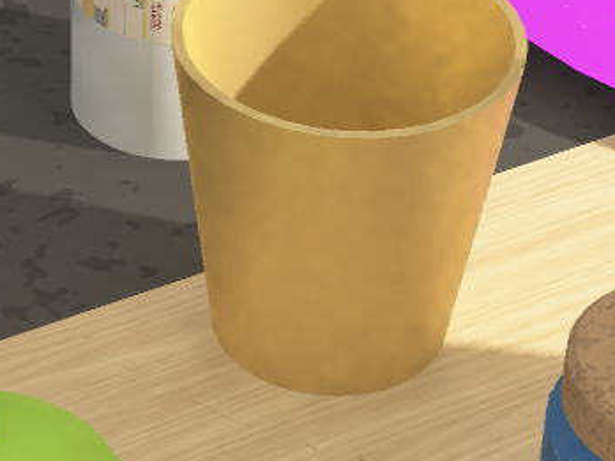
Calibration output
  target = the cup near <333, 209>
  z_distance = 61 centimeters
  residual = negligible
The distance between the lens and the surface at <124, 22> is 68.9 centimeters.
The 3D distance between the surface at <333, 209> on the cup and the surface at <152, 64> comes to 9.5 centimeters.
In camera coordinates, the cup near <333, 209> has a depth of 61 centimeters.
